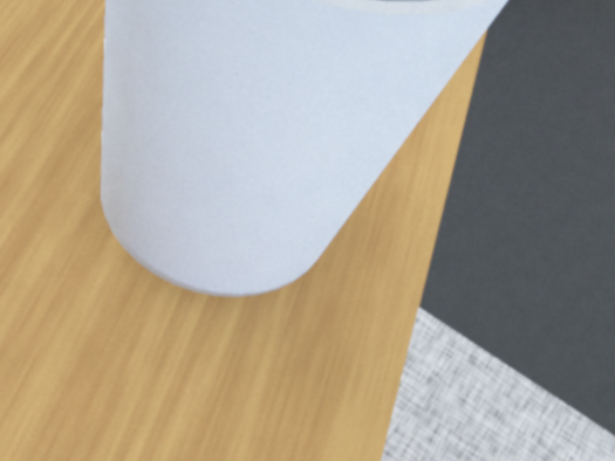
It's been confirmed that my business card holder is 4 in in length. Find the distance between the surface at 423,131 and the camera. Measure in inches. Close to 12.4 in.
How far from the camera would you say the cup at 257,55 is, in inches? The cup at 257,55 sits about 7.5 in away.
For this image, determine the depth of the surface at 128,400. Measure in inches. About 9.4 in from the camera.
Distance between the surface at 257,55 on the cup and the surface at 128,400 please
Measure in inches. Close to 3.4 in.
